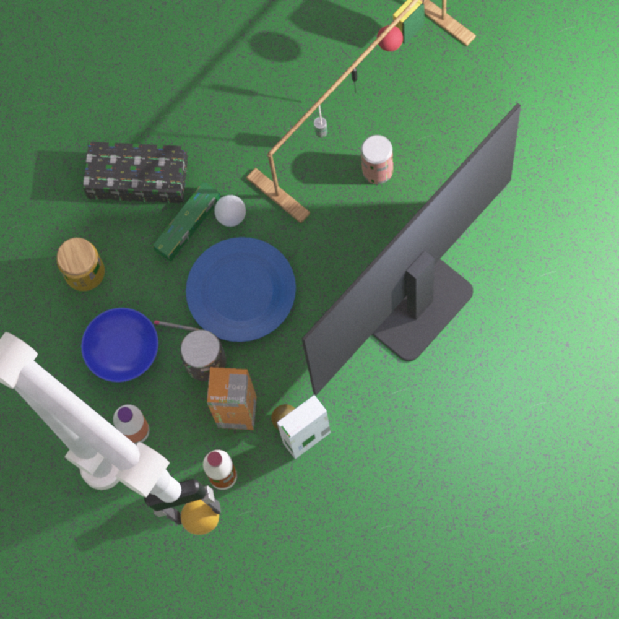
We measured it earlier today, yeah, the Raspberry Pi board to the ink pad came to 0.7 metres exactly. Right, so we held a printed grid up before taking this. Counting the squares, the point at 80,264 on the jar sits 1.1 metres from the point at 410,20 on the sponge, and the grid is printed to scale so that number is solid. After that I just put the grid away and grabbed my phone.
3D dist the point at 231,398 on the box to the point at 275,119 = 0.9 metres
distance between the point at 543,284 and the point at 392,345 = 0.4 metres
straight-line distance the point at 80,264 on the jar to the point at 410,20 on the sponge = 1.1 metres
